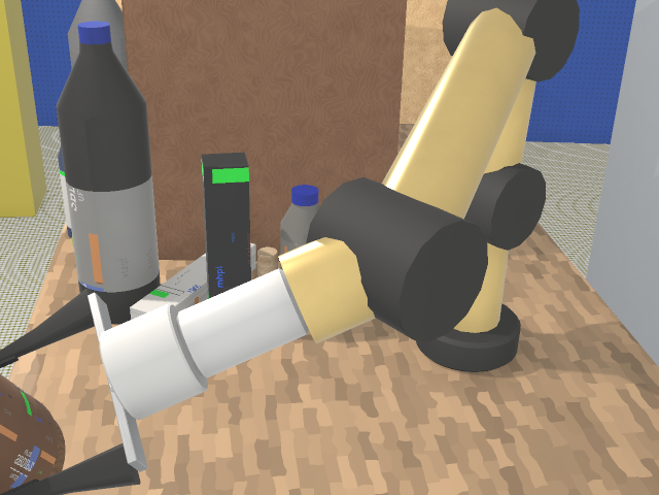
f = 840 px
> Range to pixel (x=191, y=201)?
roughly 1009 mm
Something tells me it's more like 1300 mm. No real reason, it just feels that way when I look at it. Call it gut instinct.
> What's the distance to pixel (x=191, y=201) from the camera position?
roughly 1009 mm
